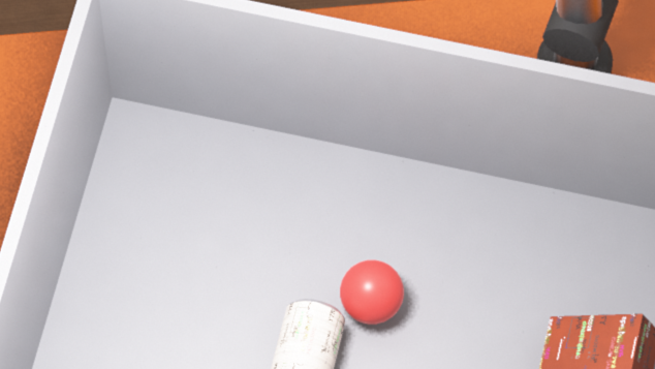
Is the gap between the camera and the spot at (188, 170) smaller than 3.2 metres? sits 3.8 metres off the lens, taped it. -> no
